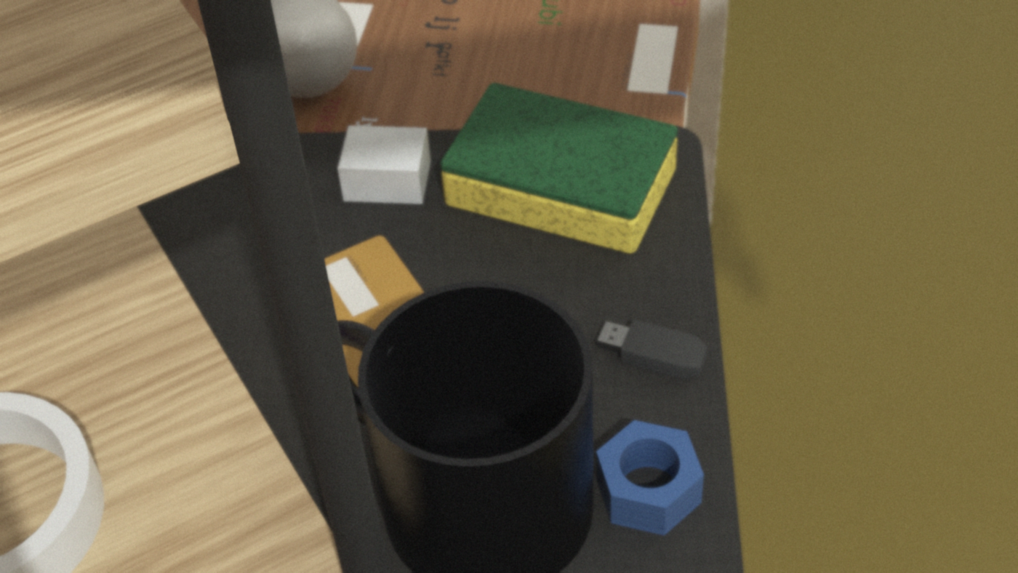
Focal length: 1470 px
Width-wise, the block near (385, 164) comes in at 4.4 cm.
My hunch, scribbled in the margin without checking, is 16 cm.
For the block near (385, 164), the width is 4.4 cm.
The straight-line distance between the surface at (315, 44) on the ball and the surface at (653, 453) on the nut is 28.3 cm.
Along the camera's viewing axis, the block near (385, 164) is 71.5 cm out.
